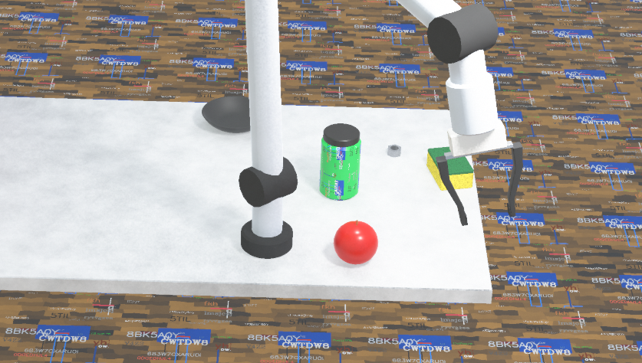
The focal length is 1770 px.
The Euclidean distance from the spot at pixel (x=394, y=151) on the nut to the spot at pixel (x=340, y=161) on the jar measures 0.22 metres.
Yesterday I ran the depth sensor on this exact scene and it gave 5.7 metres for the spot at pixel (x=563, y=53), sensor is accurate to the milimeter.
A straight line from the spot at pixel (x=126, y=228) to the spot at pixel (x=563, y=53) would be 2.78 metres long.
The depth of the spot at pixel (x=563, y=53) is 5.7 metres.
